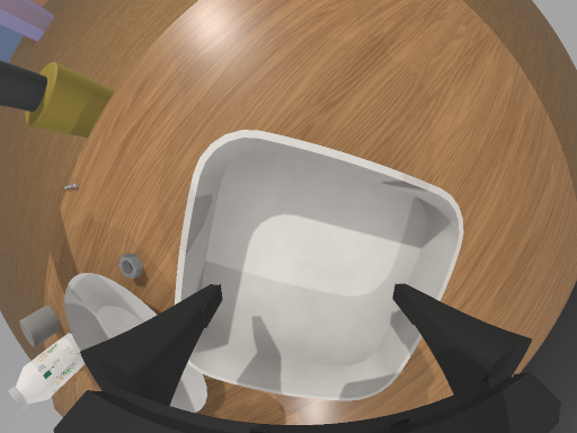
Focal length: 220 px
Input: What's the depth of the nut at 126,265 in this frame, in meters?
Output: 0.16
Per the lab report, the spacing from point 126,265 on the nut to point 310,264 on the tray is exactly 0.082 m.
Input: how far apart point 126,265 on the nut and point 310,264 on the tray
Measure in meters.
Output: 0.082
